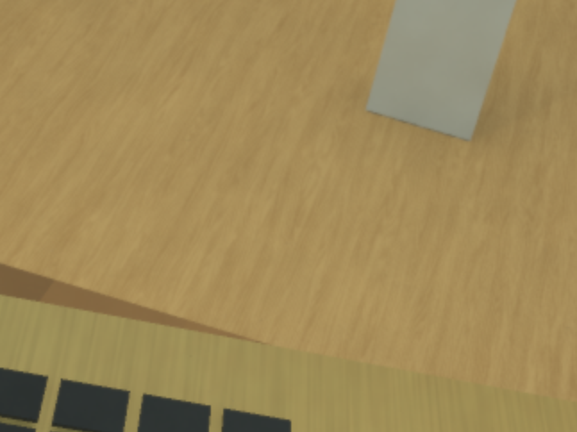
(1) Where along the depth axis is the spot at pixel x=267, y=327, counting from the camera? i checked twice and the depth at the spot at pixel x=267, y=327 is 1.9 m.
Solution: 1.9 m.
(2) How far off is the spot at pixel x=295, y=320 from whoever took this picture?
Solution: 1.926 m.
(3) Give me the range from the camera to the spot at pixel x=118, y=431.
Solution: 0.412 m.
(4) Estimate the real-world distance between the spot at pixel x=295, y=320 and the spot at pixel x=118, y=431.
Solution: 1.516 m.
